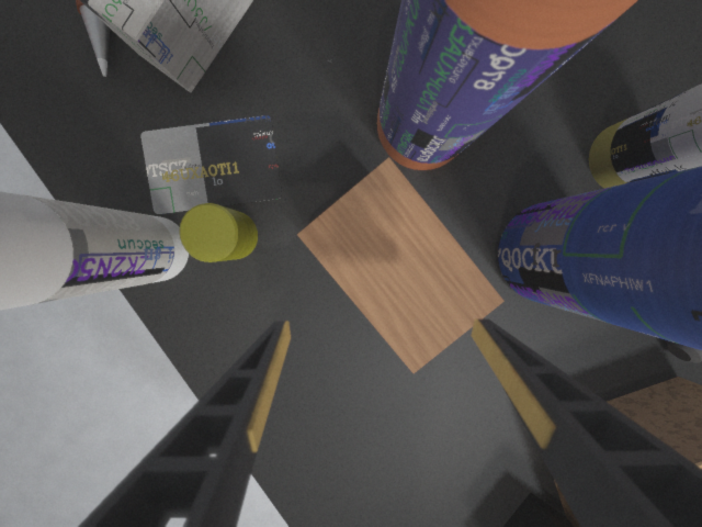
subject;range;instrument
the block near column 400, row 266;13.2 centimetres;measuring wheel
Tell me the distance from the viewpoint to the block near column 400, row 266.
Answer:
The depth is 13.2 centimetres.
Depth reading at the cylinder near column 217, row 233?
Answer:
Depth: 14.7 centimetres.
